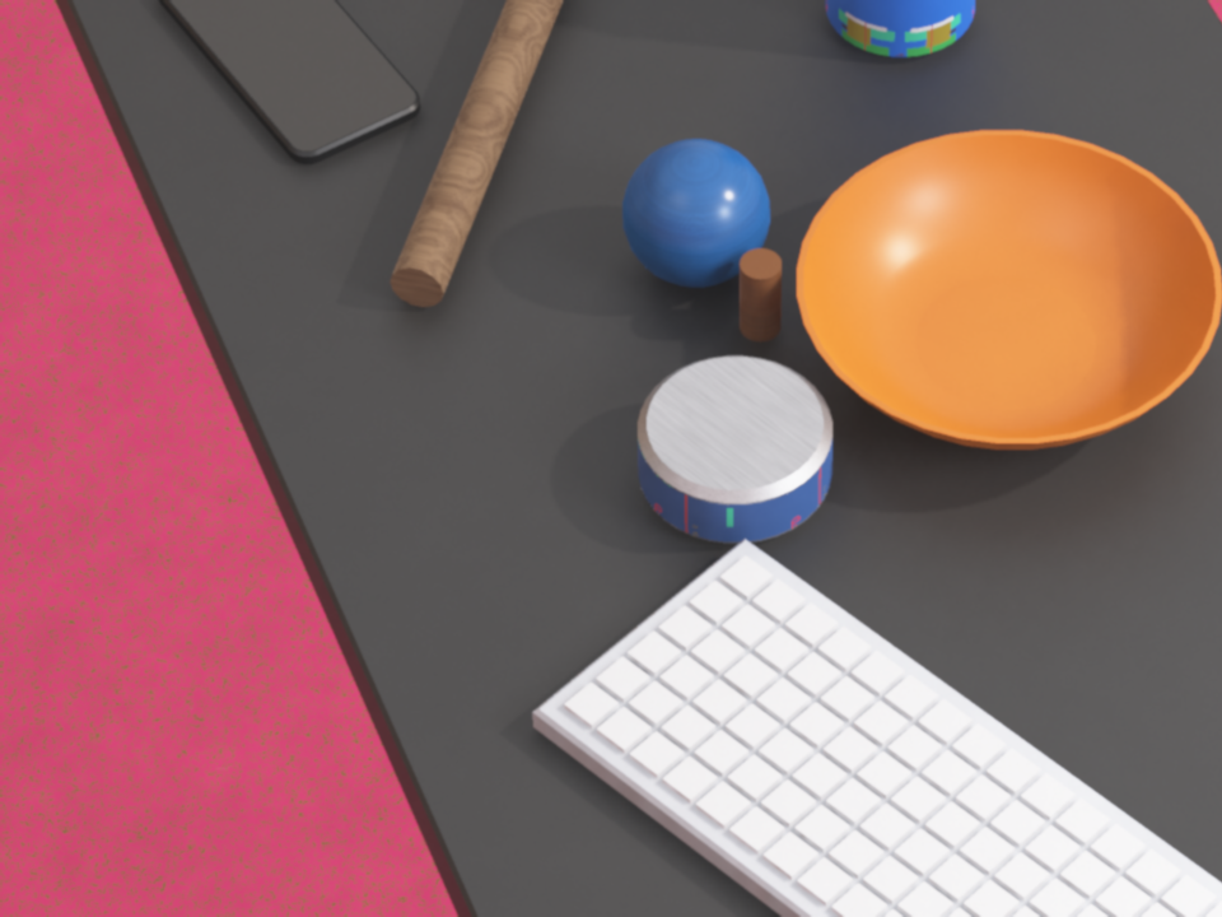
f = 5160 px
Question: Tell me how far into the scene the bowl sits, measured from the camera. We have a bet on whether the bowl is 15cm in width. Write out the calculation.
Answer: Actual span ≈ 18.8 cm
Edges: (797, 289), (1221, 289)
Span in pixels = 1221 - 797 = 424 px
Distance from the camera = focal length × actual span / span in pixels = 5160 × 18.8 / 424 = 228.8 cm
